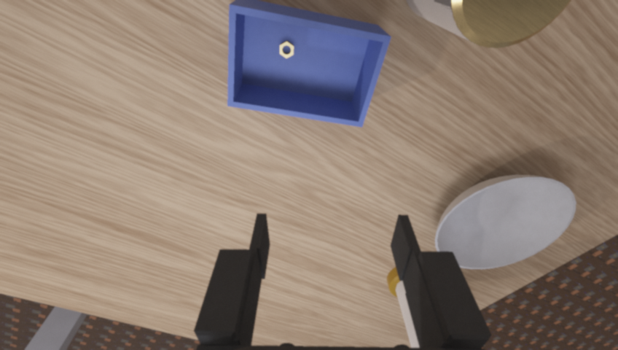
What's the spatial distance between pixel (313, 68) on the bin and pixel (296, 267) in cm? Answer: 32.8 centimeters
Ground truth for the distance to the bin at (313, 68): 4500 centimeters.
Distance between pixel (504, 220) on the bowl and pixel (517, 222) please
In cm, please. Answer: 1.6 centimeters
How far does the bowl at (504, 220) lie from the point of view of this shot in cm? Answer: 42.6 centimeters
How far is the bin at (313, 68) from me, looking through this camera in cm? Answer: 4500 centimeters can't be right. It looks like about 29.1 centimeters.
